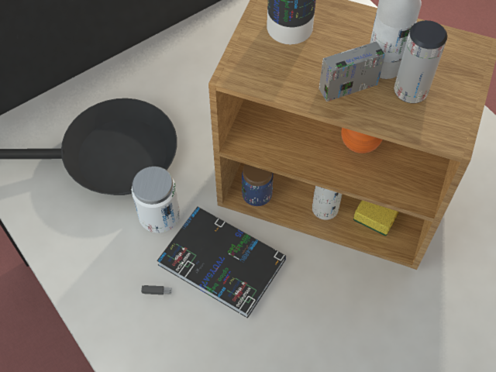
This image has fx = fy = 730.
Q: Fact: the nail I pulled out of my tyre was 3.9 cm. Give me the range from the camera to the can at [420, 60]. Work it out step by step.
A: Physical span ≈ 5.0 cm
Edge pixels: (403, 56), (436, 67)
Span in the image = √((436 − 403)² + (67 − 56)²) = 35 px
Depth = focal length × physical span ÷ span in the image = 730 × 5.0 ÷ 35 = 104.3 cm
